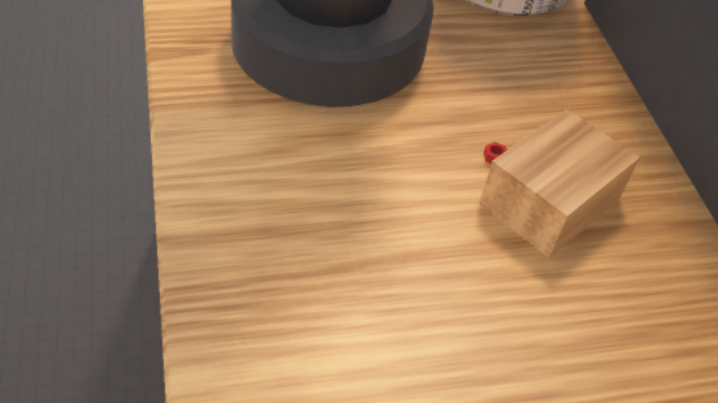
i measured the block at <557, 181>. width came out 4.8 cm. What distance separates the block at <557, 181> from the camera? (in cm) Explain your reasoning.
Real size = 4.8 cm (as stated)
Endpoints: (514, 145), (602, 213)
Size in pixels = √((602 − 514)² + (213 − 145)²) = 111 px
Focal length ≈ 830 px
Distance = focal length × real size / size in pixels = 830 × 4.8 / 111 = 35.9 cm
